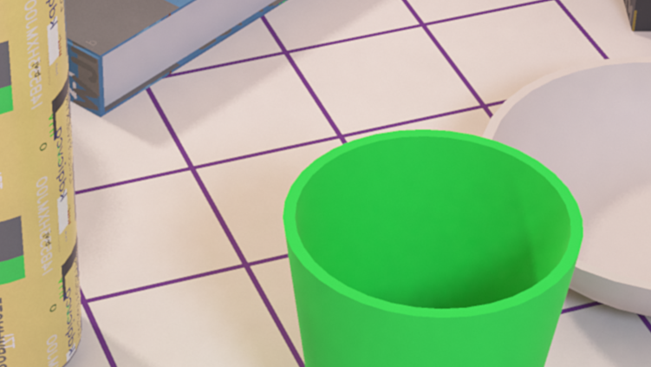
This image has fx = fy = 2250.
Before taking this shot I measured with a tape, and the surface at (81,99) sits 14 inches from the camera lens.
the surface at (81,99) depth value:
14 inches
